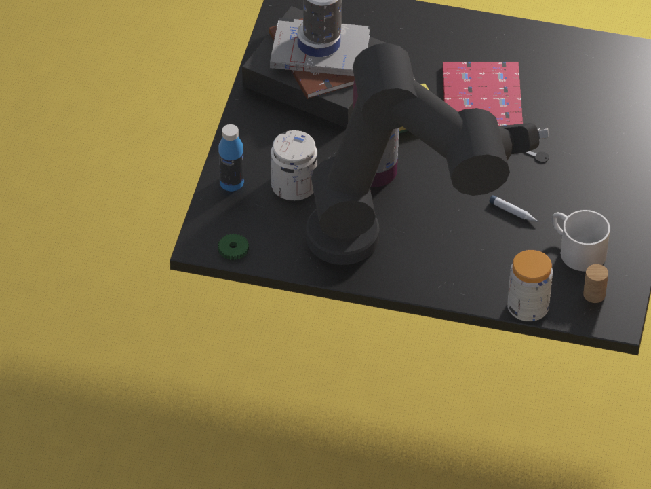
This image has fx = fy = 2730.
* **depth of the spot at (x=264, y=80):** 5.36 meters.
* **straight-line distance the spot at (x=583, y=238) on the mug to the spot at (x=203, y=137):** 1.41 meters.
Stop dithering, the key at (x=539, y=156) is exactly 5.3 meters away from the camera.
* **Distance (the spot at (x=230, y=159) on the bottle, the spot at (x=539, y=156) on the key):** 0.61 meters.
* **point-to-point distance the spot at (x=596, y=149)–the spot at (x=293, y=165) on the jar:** 0.61 meters.
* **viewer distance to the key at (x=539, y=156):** 5.3 meters.
